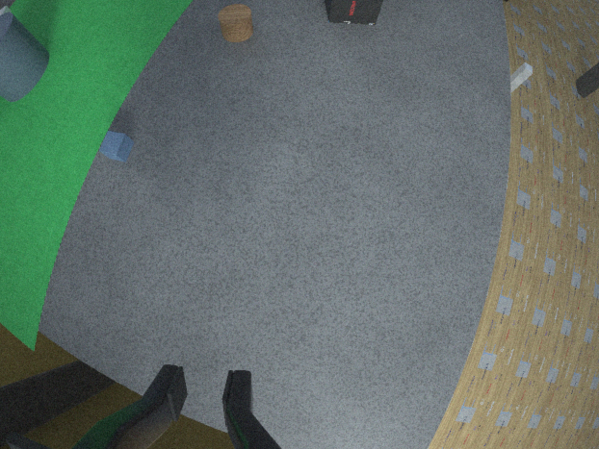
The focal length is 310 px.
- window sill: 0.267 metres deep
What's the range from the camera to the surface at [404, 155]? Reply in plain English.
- The camera sees the surface at [404, 155] at a depth of 0.231 metres.
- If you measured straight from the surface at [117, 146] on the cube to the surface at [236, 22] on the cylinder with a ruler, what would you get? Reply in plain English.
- As the crow flies, the surface at [117, 146] on the cube to the surface at [236, 22] on the cylinder is 0.142 metres.
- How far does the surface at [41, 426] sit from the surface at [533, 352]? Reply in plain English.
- In the real scene, the surface at [533, 352] and the surface at [41, 426] are separated by 1.671 metres, point to point.
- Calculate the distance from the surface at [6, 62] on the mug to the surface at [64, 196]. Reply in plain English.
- The surface at [6, 62] on the mug and the surface at [64, 196] are 0.17 metres apart.
